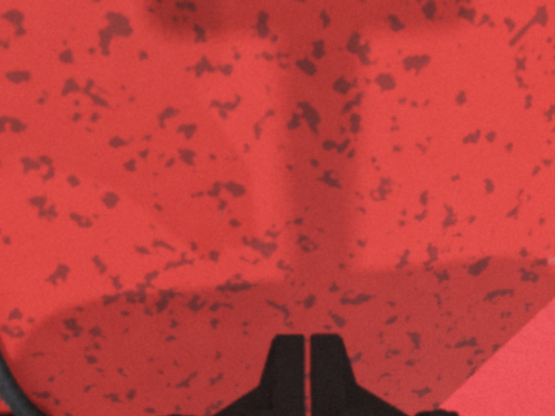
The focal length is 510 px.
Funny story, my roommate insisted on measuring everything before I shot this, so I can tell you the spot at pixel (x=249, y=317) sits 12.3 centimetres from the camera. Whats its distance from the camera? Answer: 12.3 centimetres.
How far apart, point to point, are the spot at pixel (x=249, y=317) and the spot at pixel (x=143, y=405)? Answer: Around 3.7 centimetres.
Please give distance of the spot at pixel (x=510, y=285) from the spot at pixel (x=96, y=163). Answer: Around 10.6 centimetres.
